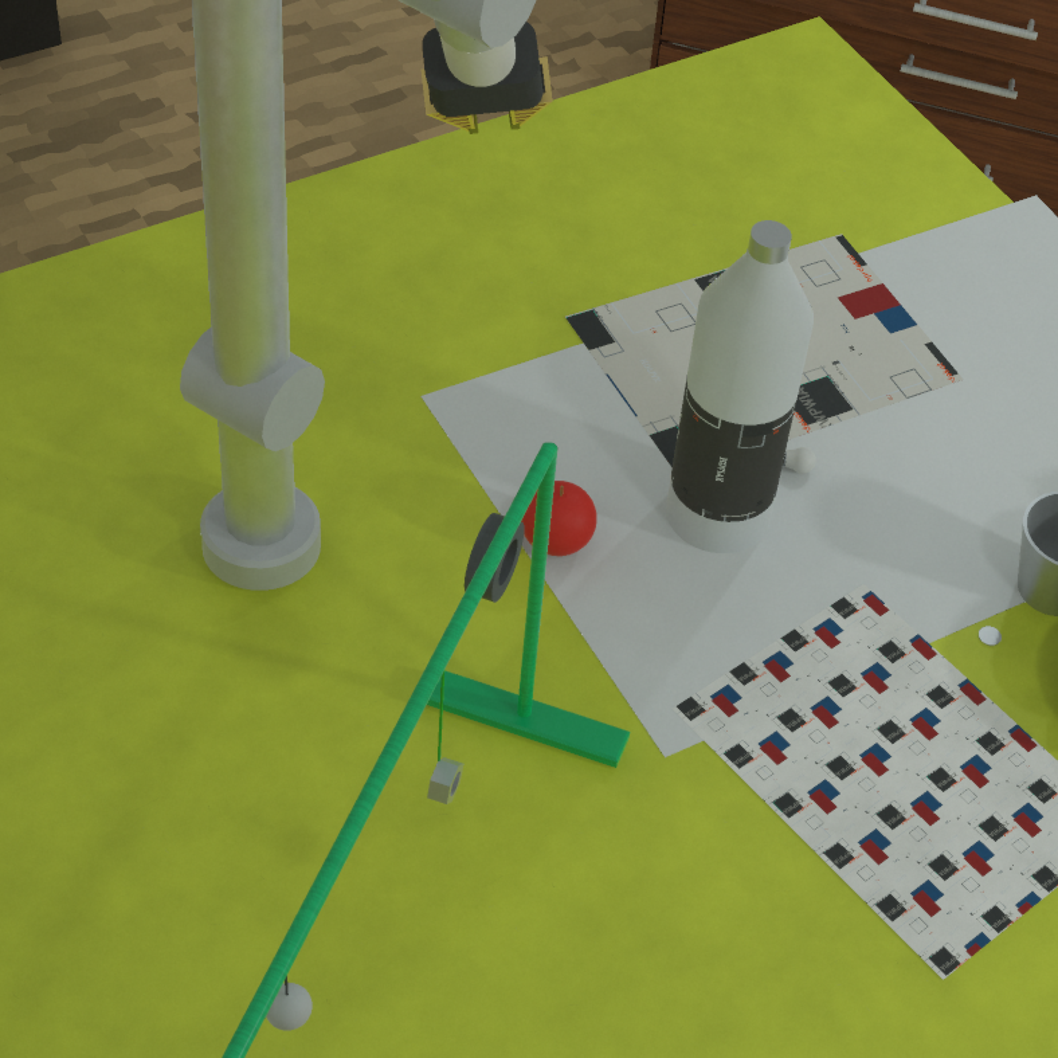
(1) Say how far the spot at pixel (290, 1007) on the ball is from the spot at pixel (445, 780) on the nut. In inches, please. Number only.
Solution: 8.9
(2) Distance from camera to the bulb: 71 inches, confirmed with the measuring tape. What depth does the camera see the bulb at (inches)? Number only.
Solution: 71
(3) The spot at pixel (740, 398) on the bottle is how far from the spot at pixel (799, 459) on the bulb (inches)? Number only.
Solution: 7.9
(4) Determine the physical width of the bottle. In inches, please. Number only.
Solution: 3.3
